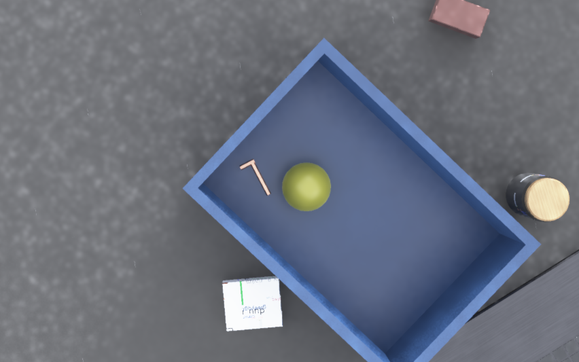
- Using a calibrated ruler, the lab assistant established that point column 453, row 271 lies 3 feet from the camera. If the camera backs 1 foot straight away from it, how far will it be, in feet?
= 4
